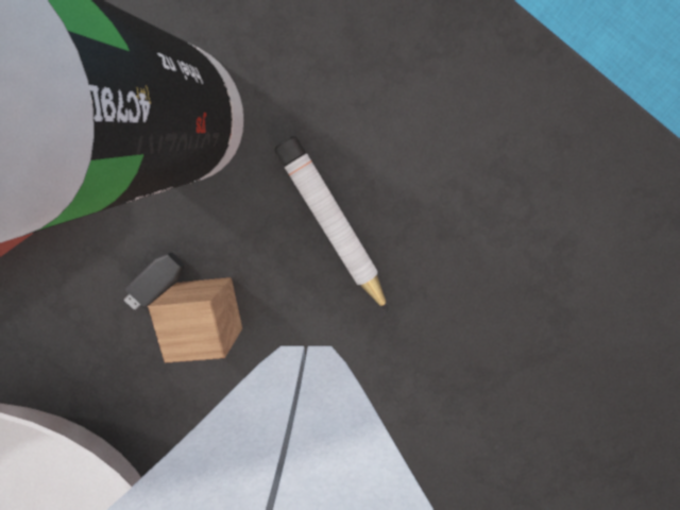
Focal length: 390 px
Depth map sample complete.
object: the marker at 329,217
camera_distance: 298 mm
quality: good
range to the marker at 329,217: 298 mm
